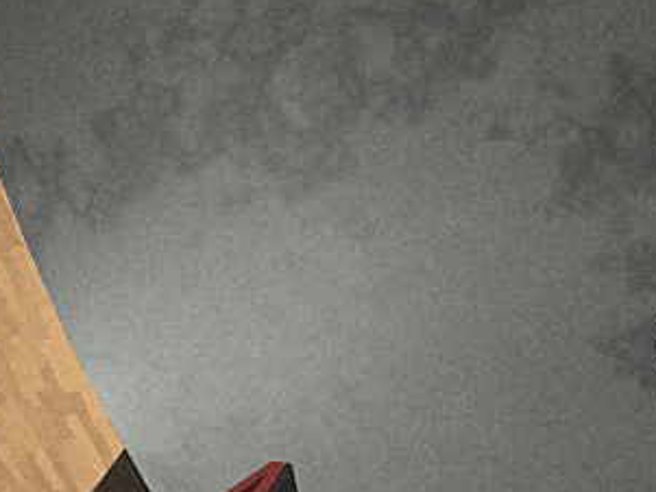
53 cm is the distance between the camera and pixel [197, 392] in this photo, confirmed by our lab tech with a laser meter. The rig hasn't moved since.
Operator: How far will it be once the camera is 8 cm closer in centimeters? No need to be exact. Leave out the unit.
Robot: 45
